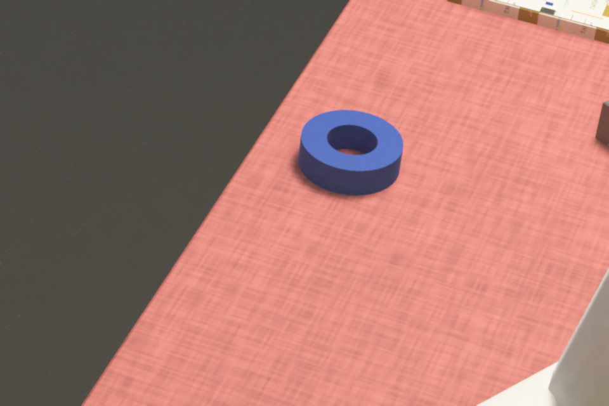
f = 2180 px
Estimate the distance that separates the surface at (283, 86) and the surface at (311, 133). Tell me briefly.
They're about 133 centimeters apart.

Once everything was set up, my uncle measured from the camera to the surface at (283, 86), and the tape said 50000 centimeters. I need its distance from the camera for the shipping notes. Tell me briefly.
I think there's been a mix-up: it looks like 268 centimeters, not 50000 centimeters.

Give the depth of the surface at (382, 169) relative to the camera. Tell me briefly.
Estimated at 133 centimeters.

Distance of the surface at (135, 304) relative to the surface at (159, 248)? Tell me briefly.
Looks like 10 centimeters.

